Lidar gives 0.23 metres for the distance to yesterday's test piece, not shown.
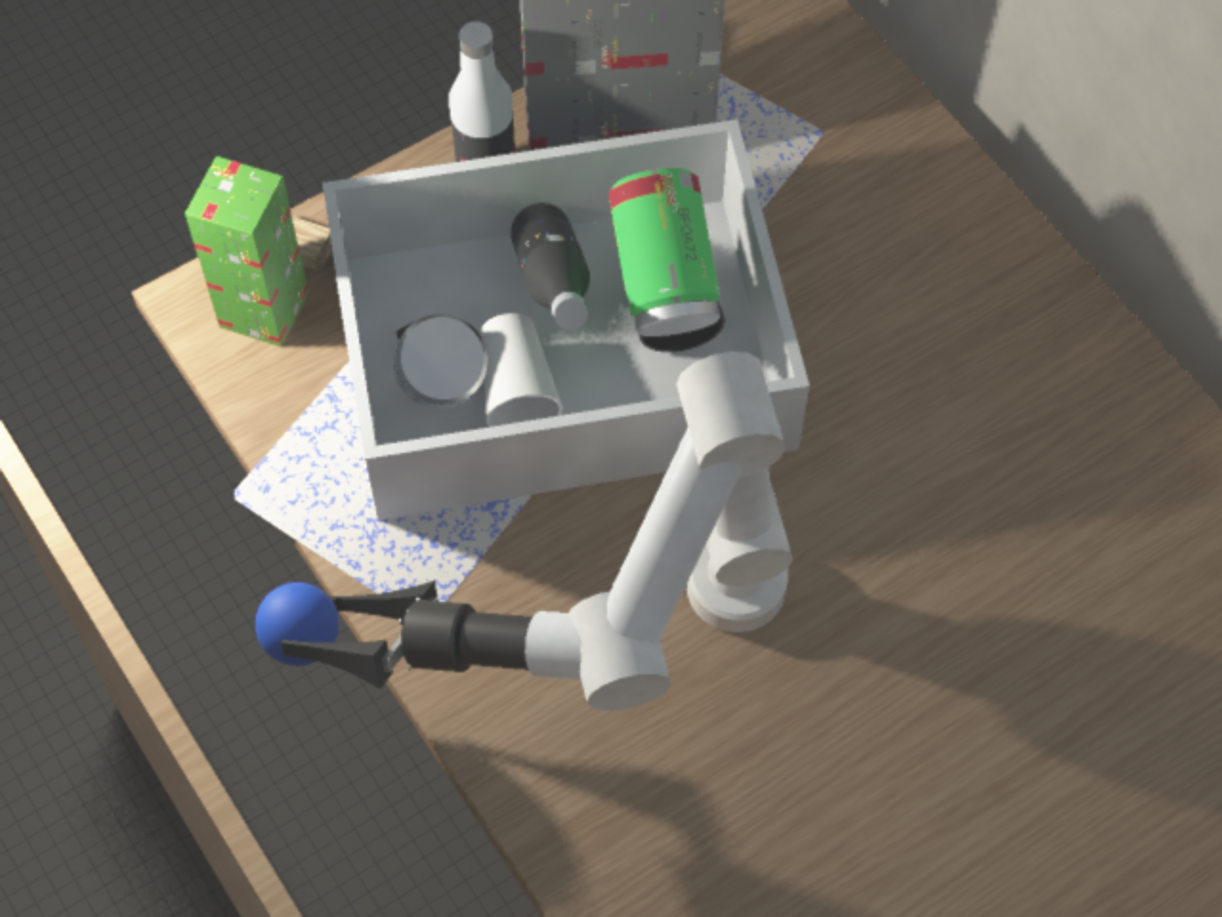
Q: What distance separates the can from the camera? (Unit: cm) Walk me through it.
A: Physical span ~ 8.5 cm
Edge pixels: (407, 394), (472, 329)
Span in the image = sqrt((472 - 407)**2 + (394 - 329)**2) = 92 px
Focal length ~ 2170 px
Distance = focal length * physical span / span in the image = 2170 * 8.5 / 92 = 200.5 cm
